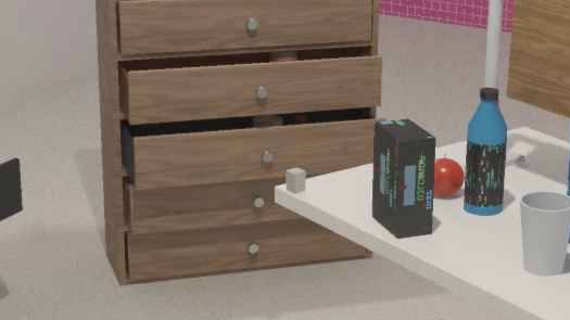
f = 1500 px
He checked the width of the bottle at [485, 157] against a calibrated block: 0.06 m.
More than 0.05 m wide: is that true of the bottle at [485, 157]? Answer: yep
